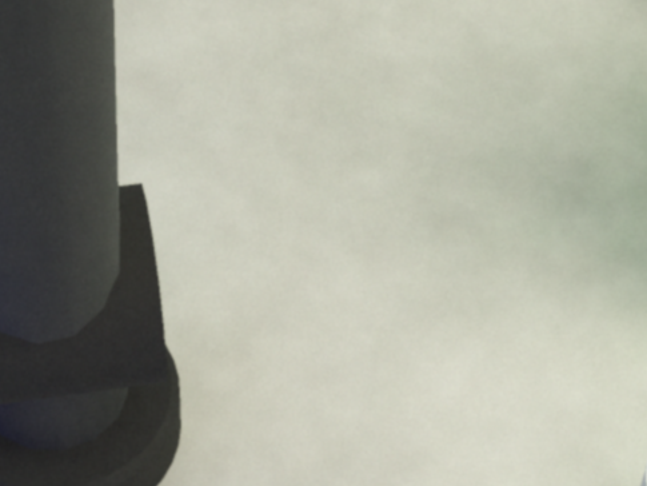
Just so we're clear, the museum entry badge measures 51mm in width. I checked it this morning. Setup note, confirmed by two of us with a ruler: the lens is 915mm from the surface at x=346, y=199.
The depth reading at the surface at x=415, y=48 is 981mm.
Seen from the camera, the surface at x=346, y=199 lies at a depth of 915mm.
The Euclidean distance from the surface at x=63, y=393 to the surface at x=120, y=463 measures 52mm.
